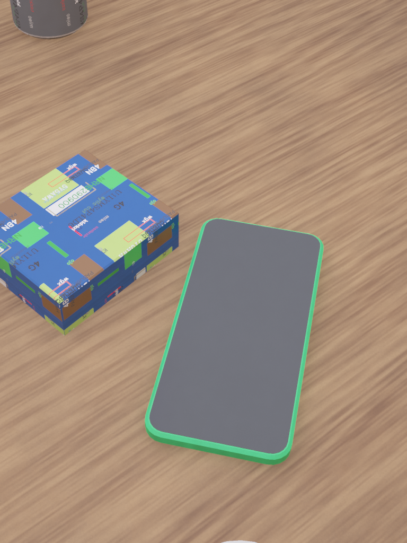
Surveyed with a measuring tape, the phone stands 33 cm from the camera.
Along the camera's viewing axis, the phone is 33 cm out.
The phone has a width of 5 cm.
